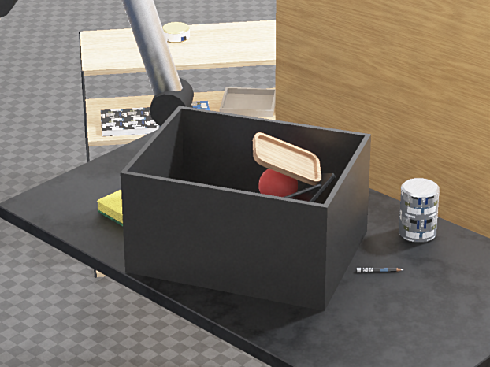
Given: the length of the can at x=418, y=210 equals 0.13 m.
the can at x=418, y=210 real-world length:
0.13 m
